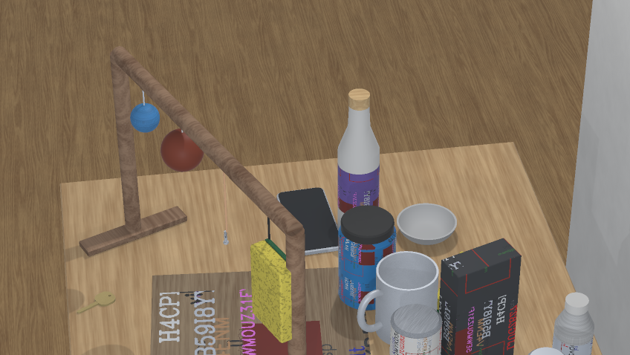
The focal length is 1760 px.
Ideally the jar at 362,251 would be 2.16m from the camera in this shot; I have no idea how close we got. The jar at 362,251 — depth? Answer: Around 2.37m.
